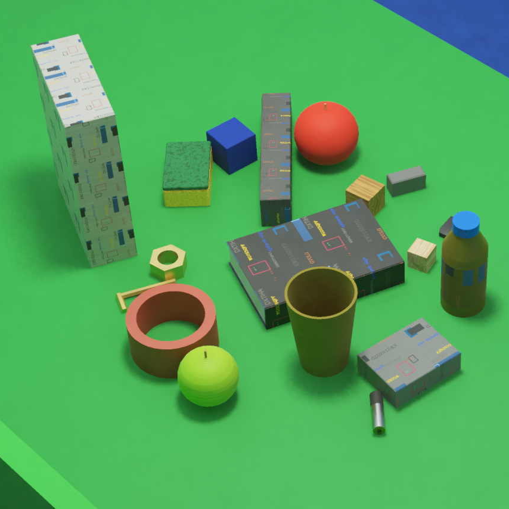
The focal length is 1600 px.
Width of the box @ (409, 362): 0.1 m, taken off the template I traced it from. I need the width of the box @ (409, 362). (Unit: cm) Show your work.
Real size ≈ 10.0 cm (as stated)
Answer: 10.0 cm
